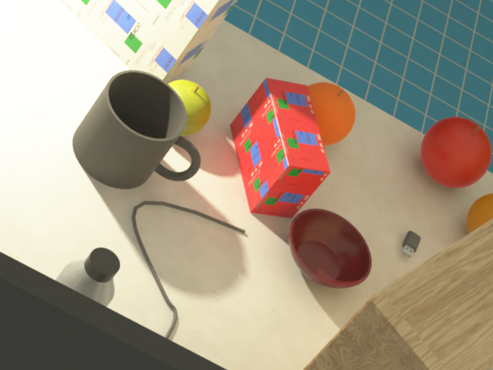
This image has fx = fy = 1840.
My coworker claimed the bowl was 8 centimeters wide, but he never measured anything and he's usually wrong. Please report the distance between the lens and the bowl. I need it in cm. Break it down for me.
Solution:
Real size ≈ 10.0 cm
Endpoints: (295, 216), (361, 282)
Apparent size = √((361 − 295)² + (282 − 216)²) = 93 px
Depth = focal length × real size ÷ apparent size = 1840 × 10.0 ÷ 93 = 197.8 cm
